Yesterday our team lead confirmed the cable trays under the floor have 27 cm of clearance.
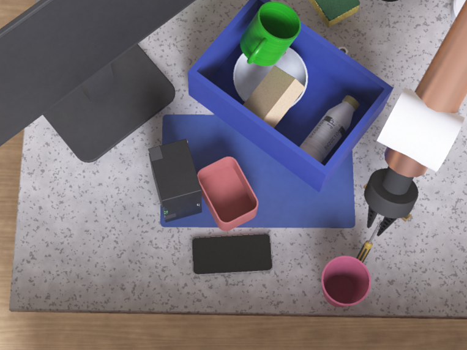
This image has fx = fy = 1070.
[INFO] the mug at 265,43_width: 8 cm
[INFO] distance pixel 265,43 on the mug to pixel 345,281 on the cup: 44 cm
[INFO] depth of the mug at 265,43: 182 cm
